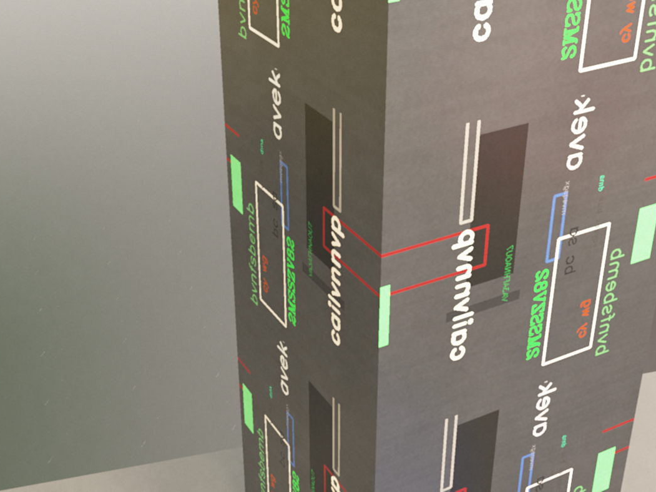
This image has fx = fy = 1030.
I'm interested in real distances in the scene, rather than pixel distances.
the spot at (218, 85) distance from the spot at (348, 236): 2.964 metres
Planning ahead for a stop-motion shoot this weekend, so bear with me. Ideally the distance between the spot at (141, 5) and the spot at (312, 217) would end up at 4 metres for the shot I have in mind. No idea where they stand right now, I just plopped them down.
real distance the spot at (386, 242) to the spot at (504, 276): 0.032 metres
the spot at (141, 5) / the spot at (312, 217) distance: 3.766 metres
